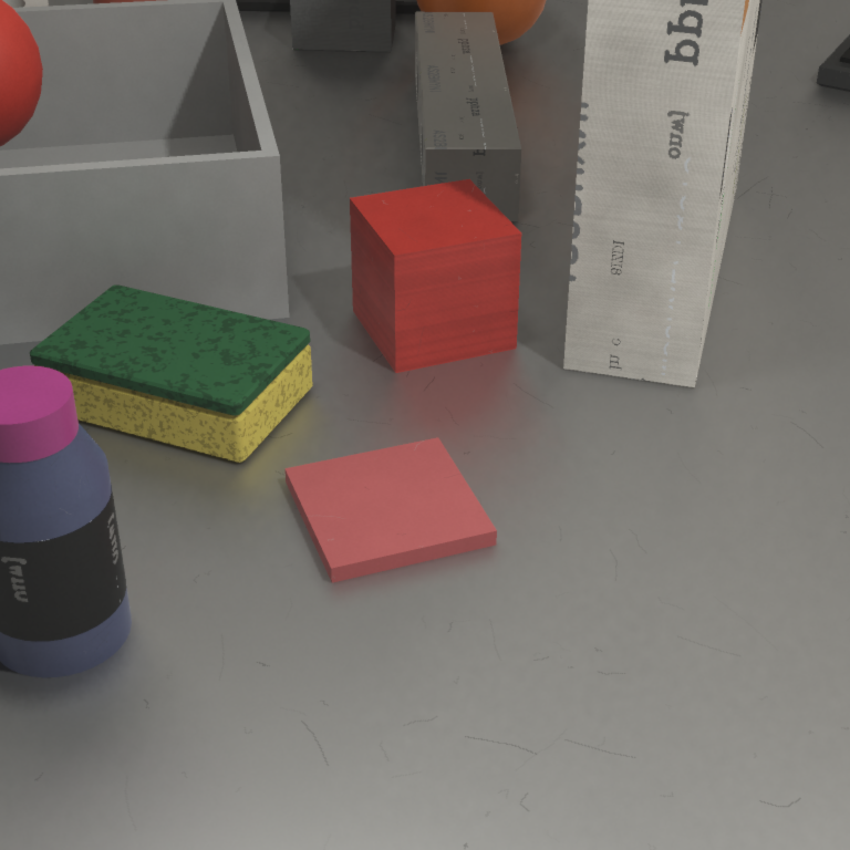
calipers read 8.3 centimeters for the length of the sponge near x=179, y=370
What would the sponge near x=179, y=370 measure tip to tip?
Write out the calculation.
True size ≈ 8.3 cm (as stated)
There's nothing to calculate: the length is 8.3 cm.
